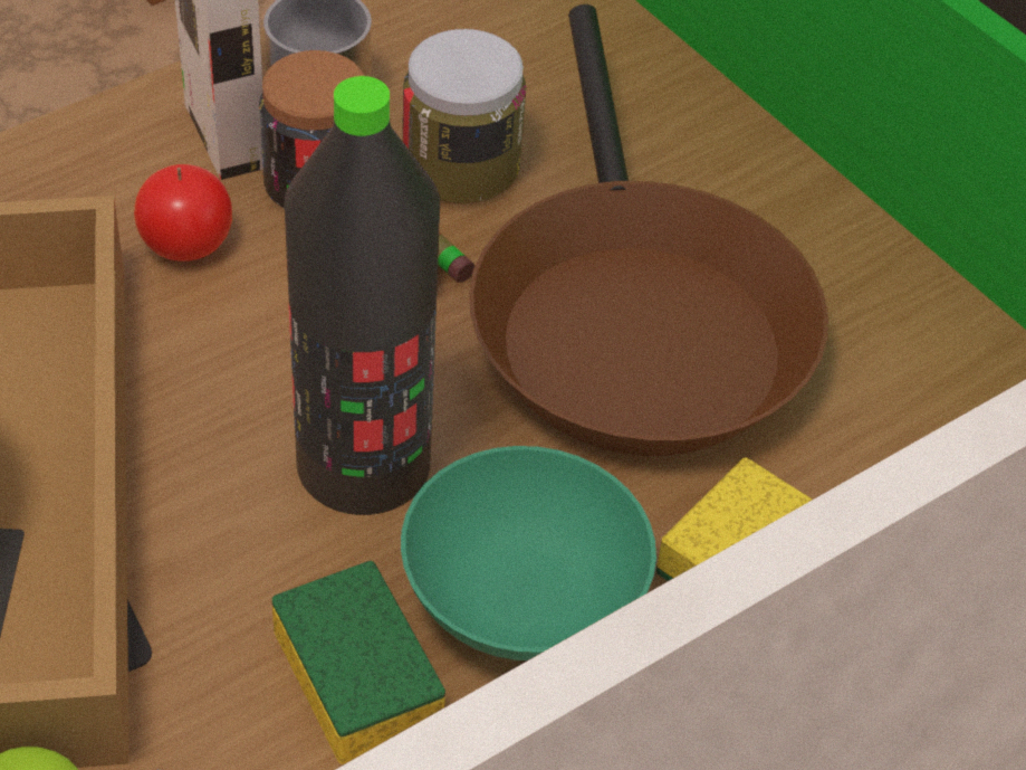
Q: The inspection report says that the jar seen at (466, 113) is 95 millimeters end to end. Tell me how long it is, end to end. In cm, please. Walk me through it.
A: Physical size = 9.5 cm (from the question)
So the length is 9.5 cm.
